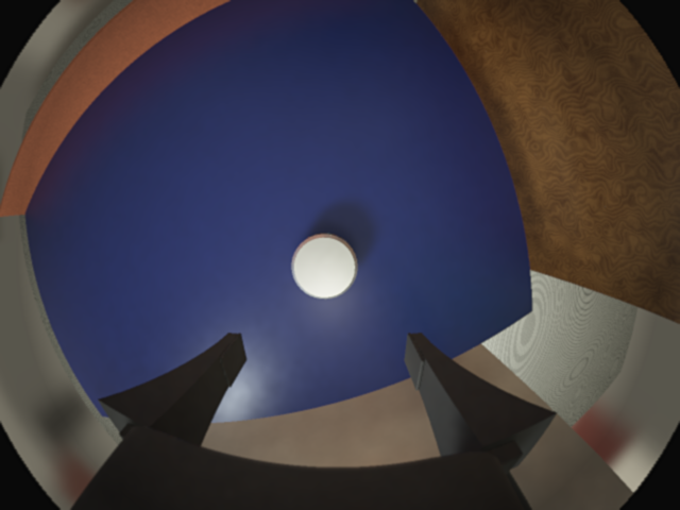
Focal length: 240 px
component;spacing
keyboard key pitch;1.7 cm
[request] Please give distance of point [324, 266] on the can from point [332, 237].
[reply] Roughly 3.7 cm.
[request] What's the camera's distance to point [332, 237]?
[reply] The depth is 29.2 cm.
